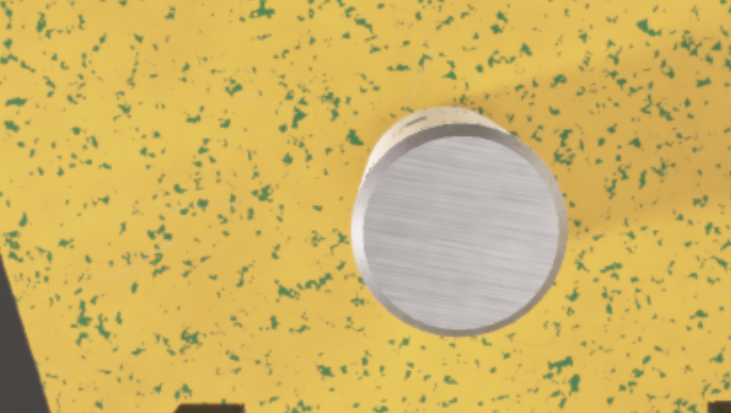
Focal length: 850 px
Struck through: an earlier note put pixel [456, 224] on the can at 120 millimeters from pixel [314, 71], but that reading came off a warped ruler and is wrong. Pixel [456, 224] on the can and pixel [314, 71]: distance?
134 millimeters

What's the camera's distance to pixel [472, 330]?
291 millimeters

